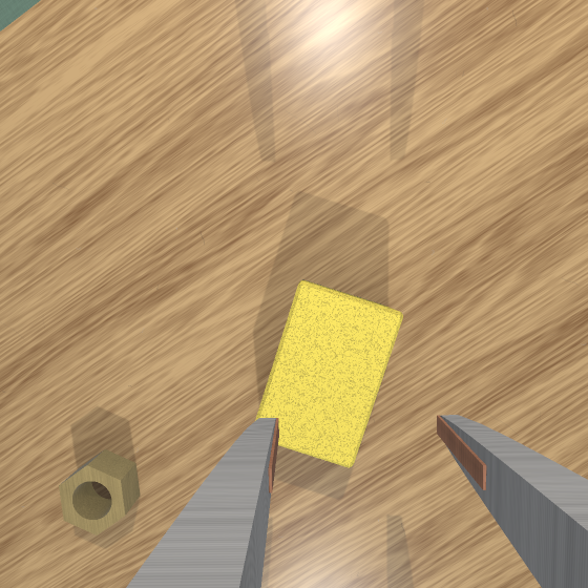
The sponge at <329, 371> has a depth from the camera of 19.6 cm.
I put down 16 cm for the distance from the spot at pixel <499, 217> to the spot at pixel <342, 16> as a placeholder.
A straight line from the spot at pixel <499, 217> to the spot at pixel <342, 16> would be 15.5 cm long.
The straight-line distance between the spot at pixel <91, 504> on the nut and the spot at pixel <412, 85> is 33 cm.
